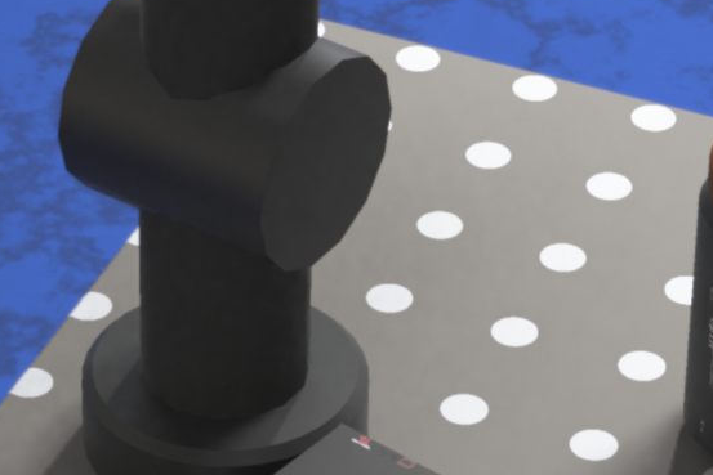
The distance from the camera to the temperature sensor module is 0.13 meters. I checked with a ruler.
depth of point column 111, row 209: 3 meters
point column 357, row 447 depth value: 1.7 meters
